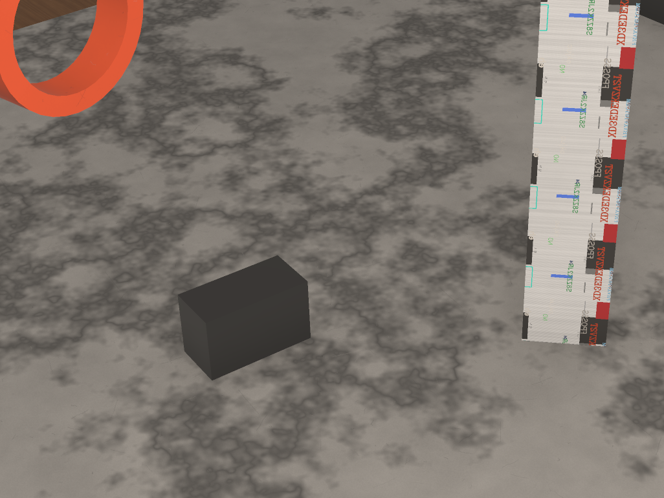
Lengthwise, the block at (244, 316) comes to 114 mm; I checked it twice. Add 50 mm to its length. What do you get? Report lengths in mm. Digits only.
164
